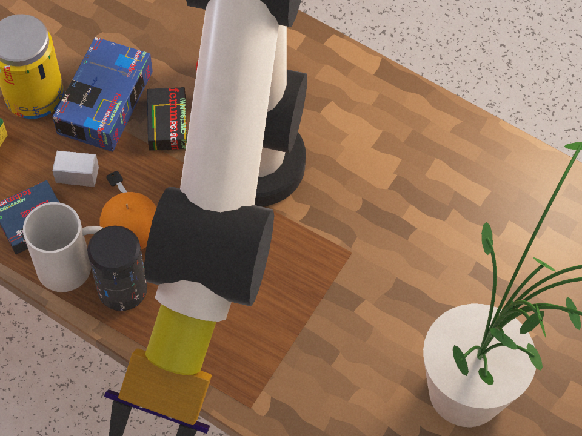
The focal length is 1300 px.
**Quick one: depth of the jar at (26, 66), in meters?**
It's 1.74 m away.

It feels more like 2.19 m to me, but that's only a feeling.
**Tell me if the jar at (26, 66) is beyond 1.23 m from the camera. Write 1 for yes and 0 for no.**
1

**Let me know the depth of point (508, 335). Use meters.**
Roughly 1.57 m.

